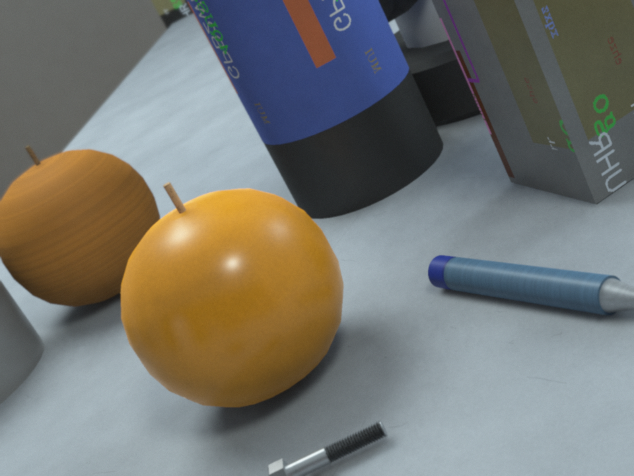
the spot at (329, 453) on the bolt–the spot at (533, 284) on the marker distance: 8 cm
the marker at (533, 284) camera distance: 27 cm
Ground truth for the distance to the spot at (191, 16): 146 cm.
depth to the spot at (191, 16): 146 cm
